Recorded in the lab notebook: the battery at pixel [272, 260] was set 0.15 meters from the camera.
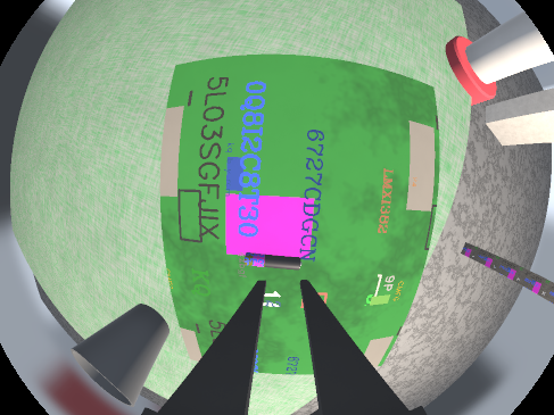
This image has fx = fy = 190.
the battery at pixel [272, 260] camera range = 0.15 meters
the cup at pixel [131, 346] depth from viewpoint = 0.11 meters
